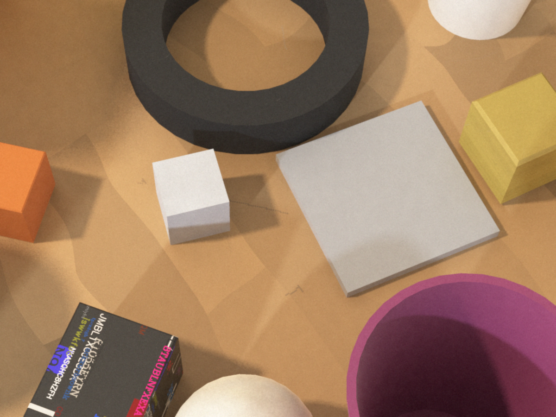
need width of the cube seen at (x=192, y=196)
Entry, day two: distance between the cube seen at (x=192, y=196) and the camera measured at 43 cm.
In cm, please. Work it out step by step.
Depth ≈ 43.0 cm (from the question)
Opposite edges: (159, 204), (225, 188)
Span in pixels = √((225 - 159)² + (204 - 188)²) = 68 px
Focal length ≈ 1100 px
Actual span = depth · span in pixels / focal length = 43.0 · 68 / 1100 = 2.7 cm
